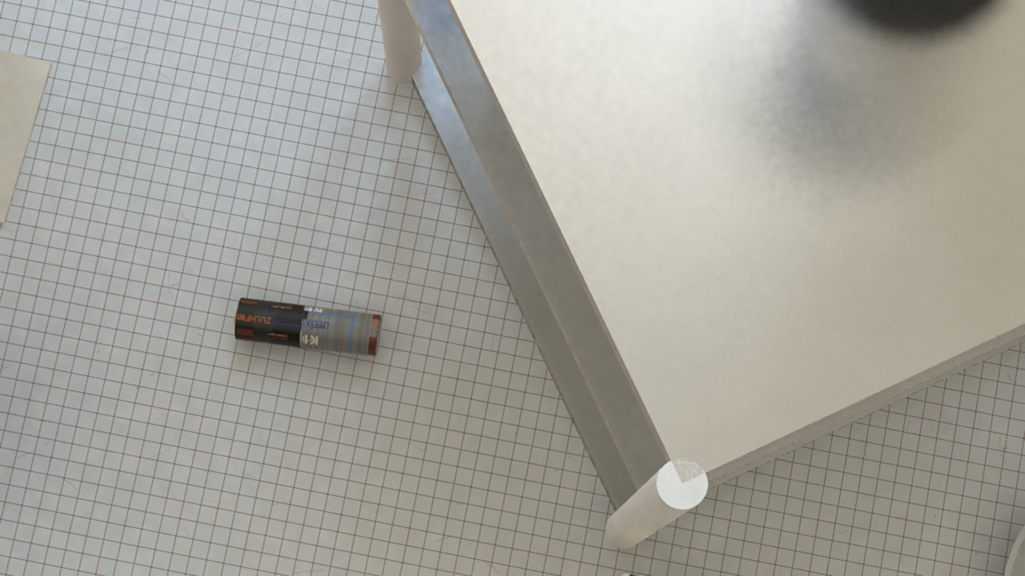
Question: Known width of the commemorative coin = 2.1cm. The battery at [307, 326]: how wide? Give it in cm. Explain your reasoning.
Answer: Distance from the camera ≈ 101.5 cm
Endpoints: (304, 347), (310, 306)
Size in pixels = sqrt((310 - 304)^2 + (347 - 306)^2) = 41 px
Focal length ≈ 2080 px
Actual size = distance from the camera * size in pixels / focal length = 101.5 * 41 / 2080 = 2.0 cm
